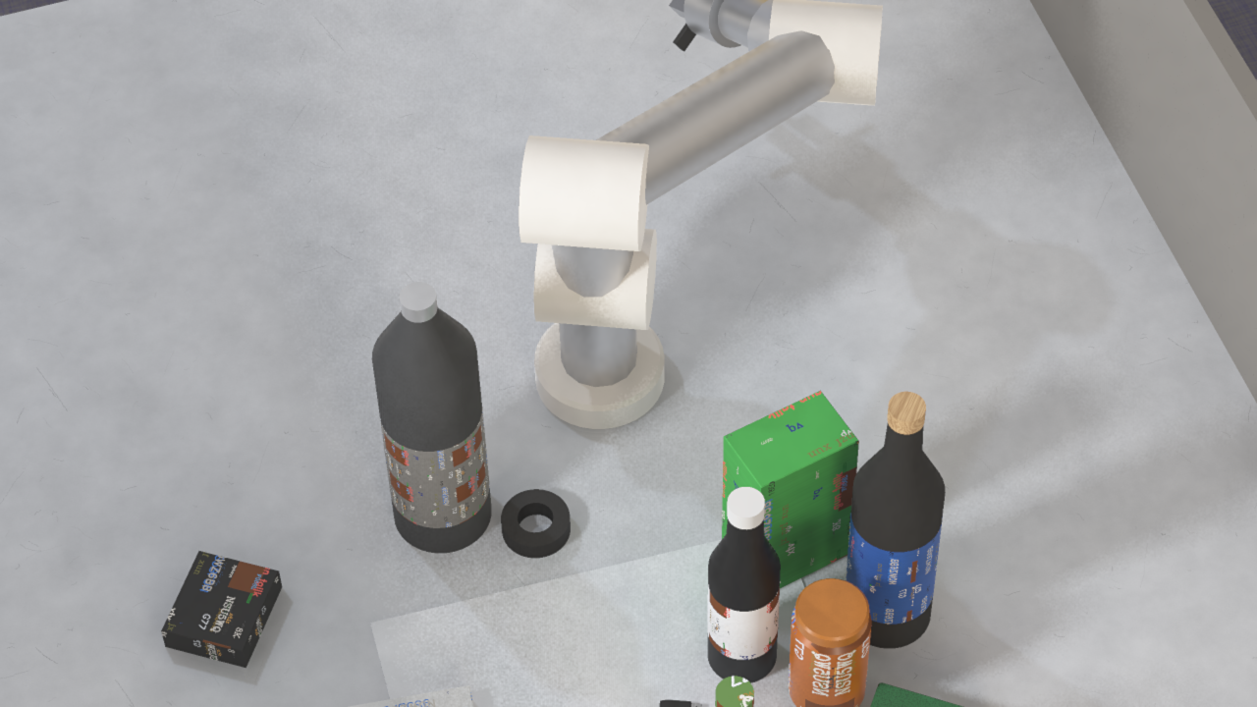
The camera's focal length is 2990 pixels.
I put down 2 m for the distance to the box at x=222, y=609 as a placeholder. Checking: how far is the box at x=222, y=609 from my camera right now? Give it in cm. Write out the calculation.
Actual span: about 8.2 cm
Edges: (180, 590), (263, 627)
Apparent span = sqrt((263 - 180)^2 + (627 - 590)^2) = 91 px
Depth = focal length * actual span / apparent span = 2990 * 8.2 / 91 = 269.4 cm
